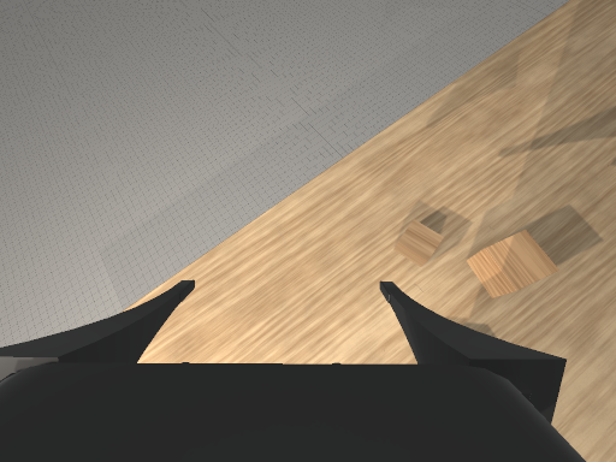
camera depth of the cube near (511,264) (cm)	24.1
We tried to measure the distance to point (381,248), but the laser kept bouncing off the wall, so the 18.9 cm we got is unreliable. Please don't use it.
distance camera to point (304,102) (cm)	161.3
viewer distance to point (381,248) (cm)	30.2
